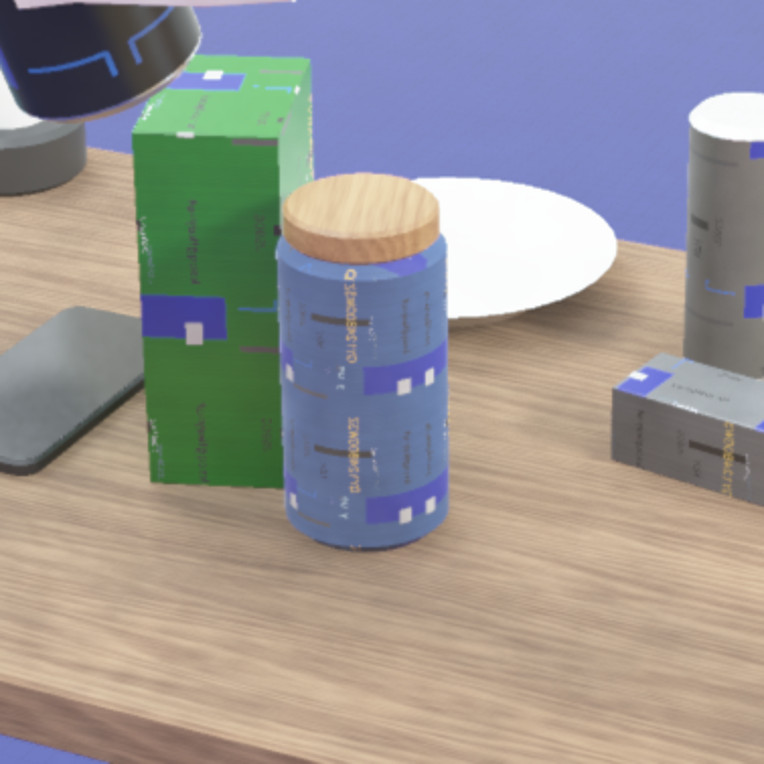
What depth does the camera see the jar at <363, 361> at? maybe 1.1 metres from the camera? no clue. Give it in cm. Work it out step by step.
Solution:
Actual size ≈ 7.1 cm
Opposite edges: (281, 364), (447, 362)
Size in the image = √((447 - 281)² + (364 - 362)²) = 166 px
Focal length ≈ 3040 px
Distance = focal length × actual size / size in the image = 3040 × 7.1 / 166 = 130.0 cm
